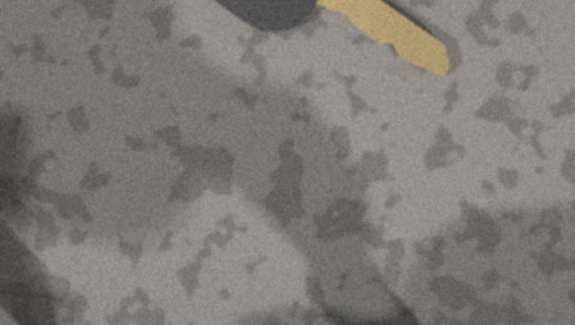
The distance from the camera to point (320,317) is 12 cm.
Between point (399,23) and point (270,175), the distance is 4 cm.
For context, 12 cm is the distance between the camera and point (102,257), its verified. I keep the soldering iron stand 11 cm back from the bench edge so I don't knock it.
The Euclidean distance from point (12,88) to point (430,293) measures 8 cm.
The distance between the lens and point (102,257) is 12 cm.
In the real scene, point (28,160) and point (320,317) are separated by 6 cm, point to point.
